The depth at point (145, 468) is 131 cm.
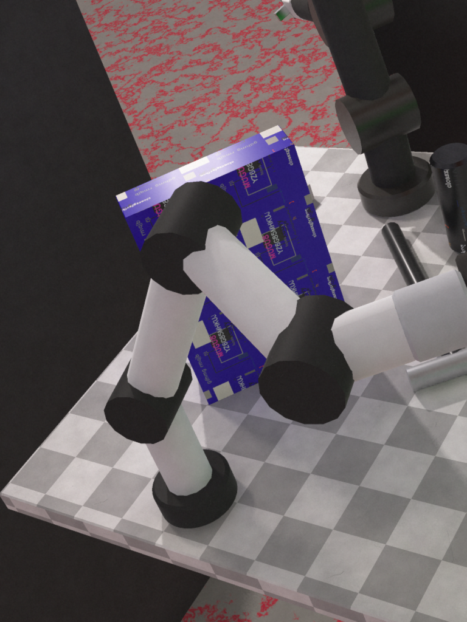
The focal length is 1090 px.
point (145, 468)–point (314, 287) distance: 30 cm.
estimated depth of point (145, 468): 131 cm.
